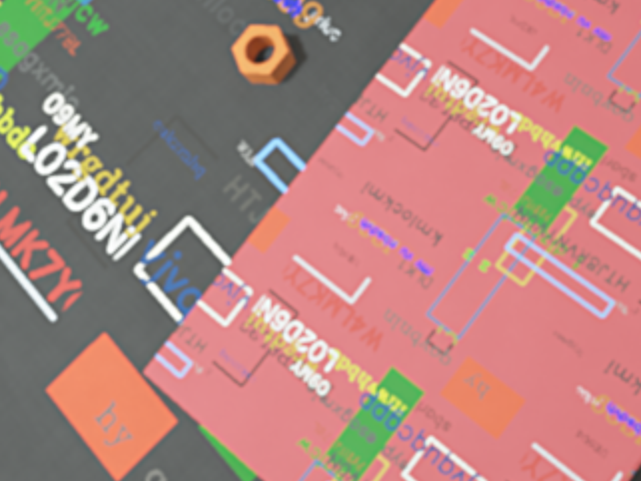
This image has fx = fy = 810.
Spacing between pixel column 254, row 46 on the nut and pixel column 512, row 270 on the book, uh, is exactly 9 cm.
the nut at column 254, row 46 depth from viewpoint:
21 cm
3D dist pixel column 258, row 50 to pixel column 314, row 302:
7 cm
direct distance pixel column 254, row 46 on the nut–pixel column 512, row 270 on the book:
9 cm
